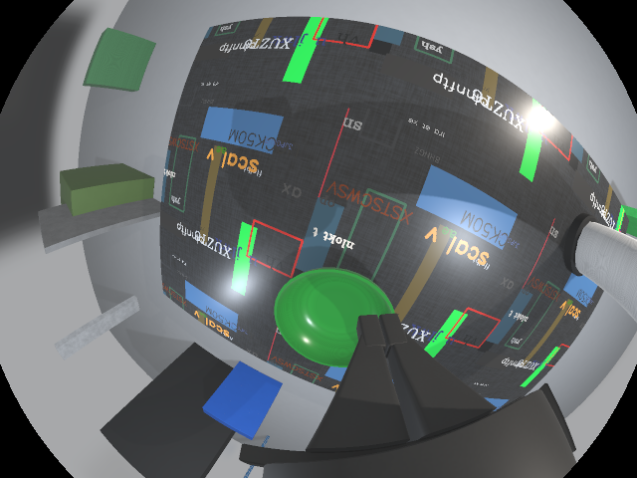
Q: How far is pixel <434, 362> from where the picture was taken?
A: 62 mm
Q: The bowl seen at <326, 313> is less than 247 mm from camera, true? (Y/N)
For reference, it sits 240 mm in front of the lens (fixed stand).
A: Y
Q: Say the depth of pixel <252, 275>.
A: 259 mm
